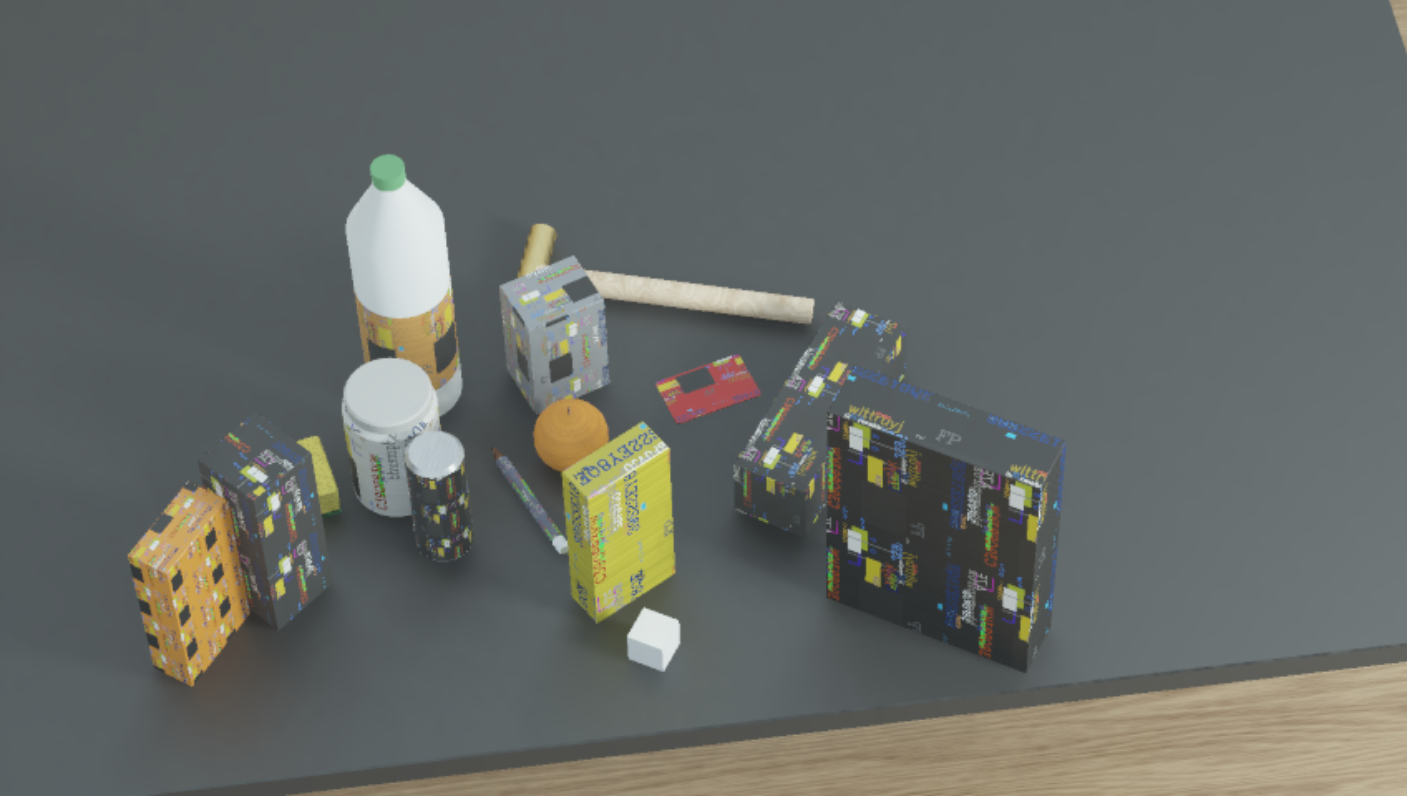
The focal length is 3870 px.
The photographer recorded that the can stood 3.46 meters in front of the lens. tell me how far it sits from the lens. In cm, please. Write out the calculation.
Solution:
Depth ≈ 346.0 cm, as given
So the depth is 346.0 cm.
